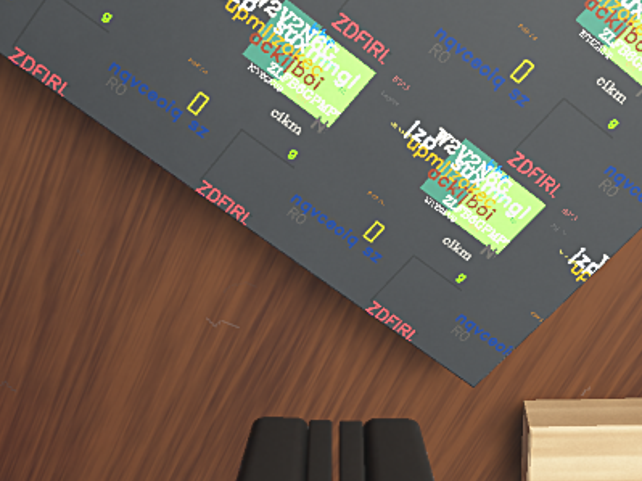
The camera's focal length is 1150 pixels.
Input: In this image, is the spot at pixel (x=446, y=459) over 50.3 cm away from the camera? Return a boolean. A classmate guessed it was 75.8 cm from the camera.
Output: false
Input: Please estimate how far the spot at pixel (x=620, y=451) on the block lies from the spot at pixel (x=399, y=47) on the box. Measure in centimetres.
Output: 14.4
